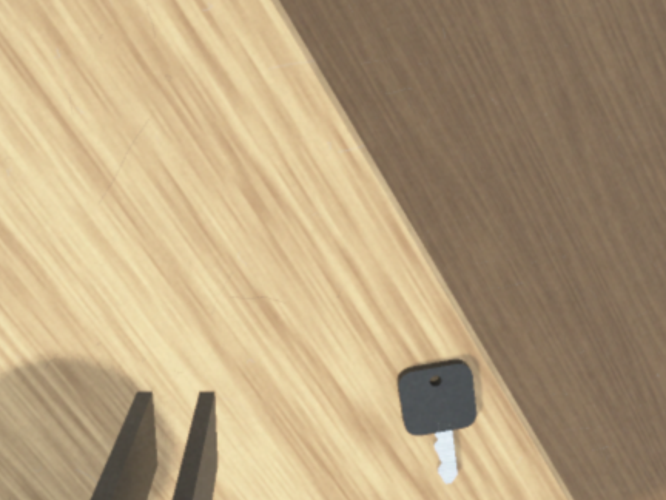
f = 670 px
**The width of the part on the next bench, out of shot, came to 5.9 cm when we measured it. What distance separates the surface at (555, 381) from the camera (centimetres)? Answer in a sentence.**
Along the camera's viewing axis, the surface at (555, 381) is 117.9 cm out.

